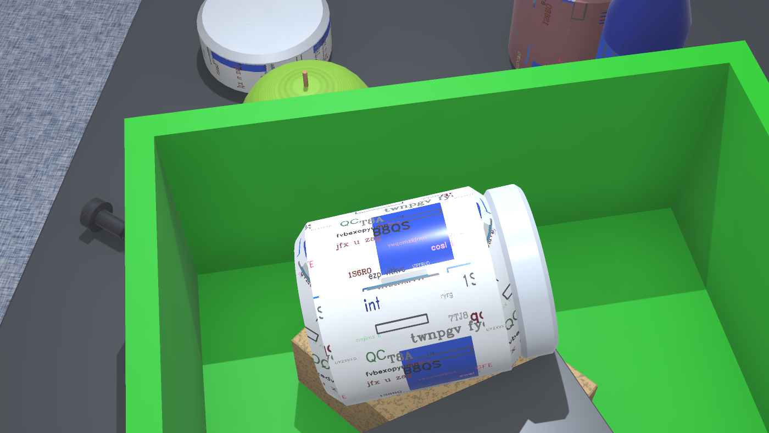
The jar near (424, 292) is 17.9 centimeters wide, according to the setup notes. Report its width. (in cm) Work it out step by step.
Actual size: about 17.9 cm (as stated)
So the width is 17.9 cm.
